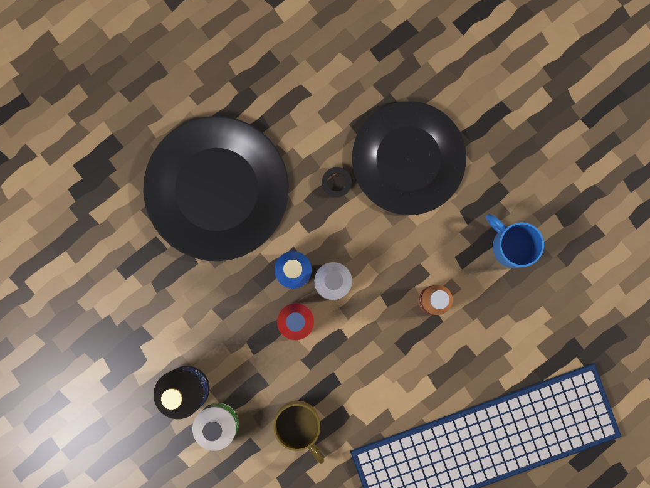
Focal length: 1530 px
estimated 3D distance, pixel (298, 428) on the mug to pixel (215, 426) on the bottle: 0.21 m
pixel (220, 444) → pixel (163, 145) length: 0.51 m
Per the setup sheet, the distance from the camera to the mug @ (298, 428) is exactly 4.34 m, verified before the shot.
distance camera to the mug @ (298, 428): 4.34 m
